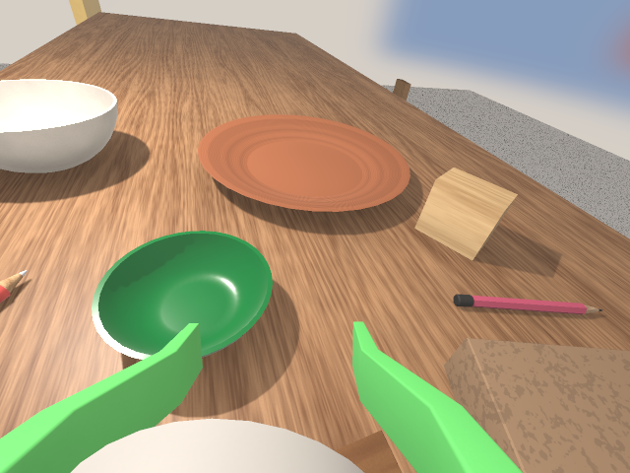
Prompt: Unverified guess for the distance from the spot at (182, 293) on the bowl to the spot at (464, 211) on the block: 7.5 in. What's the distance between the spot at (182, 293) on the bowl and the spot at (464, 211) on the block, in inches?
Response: 9.3

